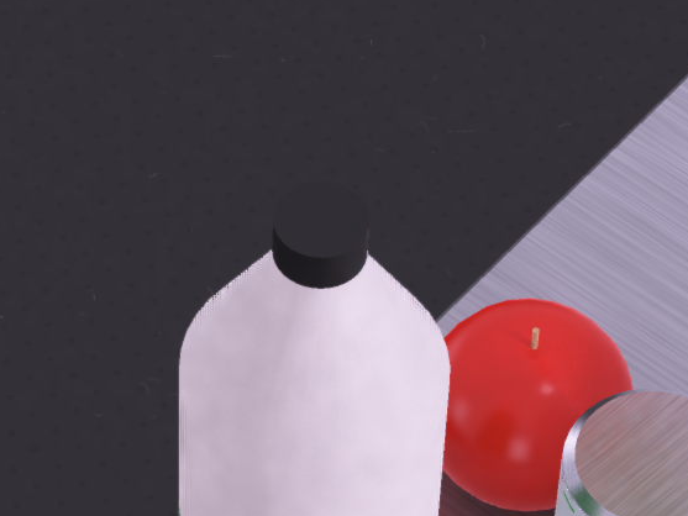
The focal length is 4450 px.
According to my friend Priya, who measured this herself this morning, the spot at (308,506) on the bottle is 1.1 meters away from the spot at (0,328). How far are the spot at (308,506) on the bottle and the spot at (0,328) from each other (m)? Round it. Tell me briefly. Straight line: 1.1 meters.
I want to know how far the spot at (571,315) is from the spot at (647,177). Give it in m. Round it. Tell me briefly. Straight line: 0.1 meters.
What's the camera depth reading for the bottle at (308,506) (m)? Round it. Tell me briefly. It's 1.1 meters away.
